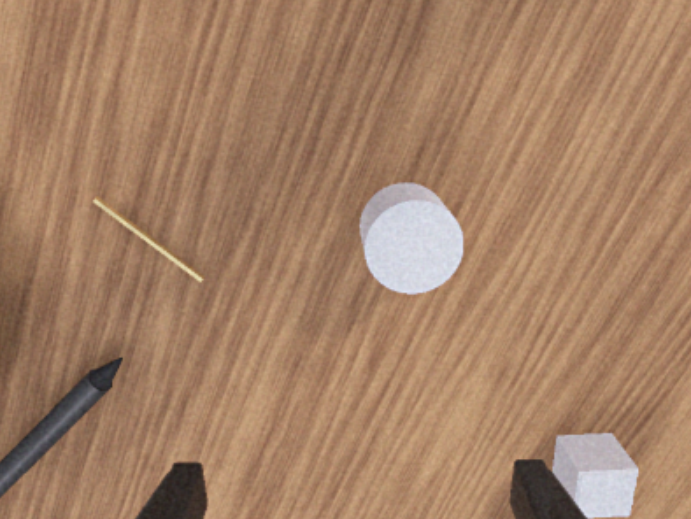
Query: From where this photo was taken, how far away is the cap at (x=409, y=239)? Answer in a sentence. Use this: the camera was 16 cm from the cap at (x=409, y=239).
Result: The depth is 16 cm.
